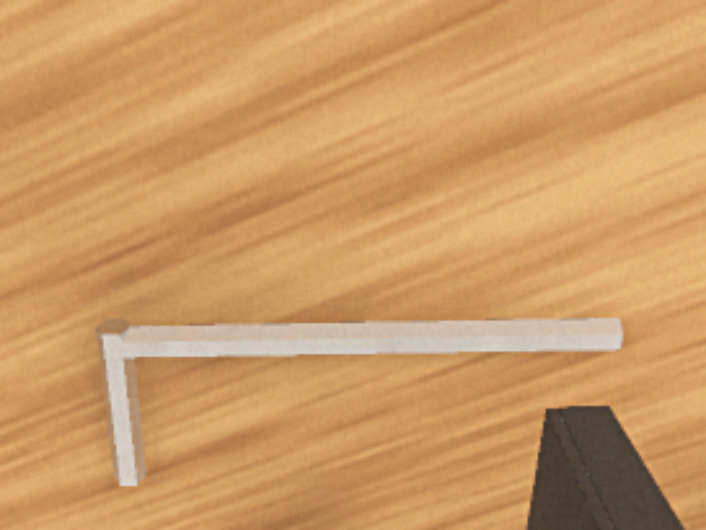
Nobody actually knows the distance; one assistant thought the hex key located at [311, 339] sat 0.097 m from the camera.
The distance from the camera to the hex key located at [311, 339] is 0.156 m.
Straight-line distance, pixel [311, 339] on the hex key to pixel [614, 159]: 0.052 m.
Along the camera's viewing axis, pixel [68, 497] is 0.174 m out.
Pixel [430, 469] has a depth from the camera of 0.177 m.
